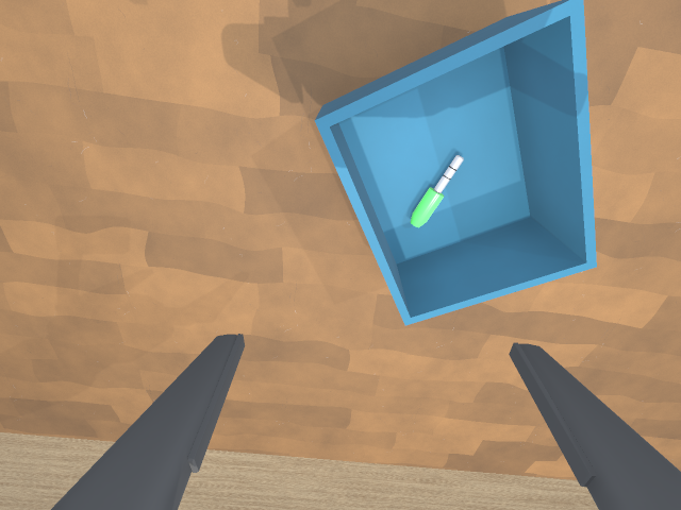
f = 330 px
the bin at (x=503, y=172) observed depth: 0.25 m
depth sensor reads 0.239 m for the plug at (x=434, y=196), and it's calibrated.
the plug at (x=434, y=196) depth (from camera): 0.239 m
